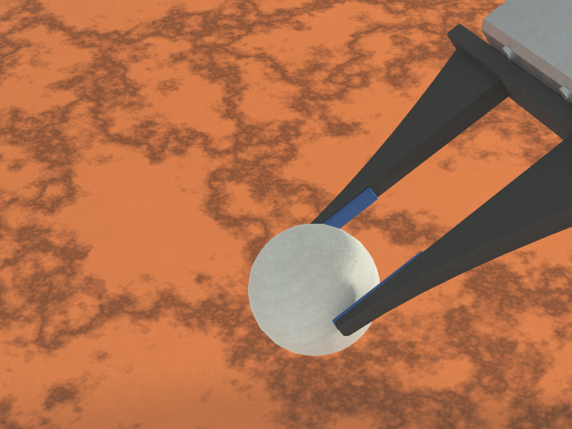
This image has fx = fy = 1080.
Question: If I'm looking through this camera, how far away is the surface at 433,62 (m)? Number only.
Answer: 0.955

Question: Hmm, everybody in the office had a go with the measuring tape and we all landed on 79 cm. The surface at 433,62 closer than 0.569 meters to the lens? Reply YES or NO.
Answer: NO.

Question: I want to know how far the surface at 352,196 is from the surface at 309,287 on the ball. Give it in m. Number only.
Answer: 0.038

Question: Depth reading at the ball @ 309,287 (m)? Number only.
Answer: 0.253

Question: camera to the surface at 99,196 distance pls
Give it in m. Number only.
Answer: 0.676

